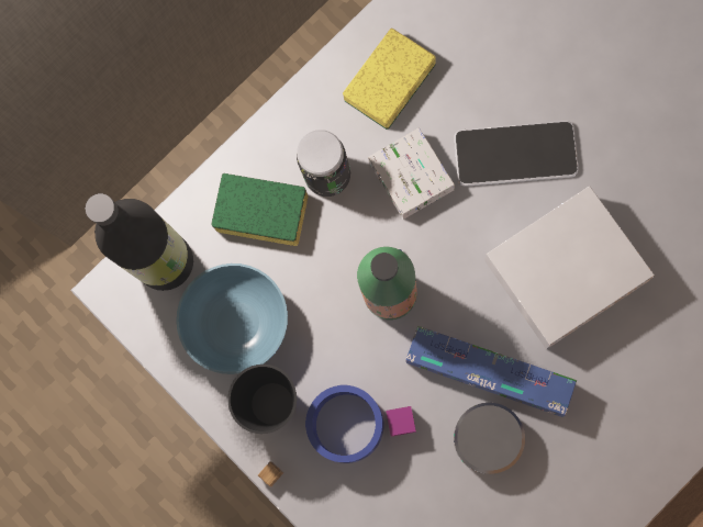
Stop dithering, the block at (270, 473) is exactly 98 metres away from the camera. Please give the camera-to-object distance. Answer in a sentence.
It looks closer to 1.44 metres, so I'd double-check that 98 metres.
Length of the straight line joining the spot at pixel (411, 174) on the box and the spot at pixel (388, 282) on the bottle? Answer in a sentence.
It's about 0.22 metres.
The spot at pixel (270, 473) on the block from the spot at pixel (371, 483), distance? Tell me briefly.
approx 0.12 metres
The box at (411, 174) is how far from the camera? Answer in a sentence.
I'd say 1.49 metres.
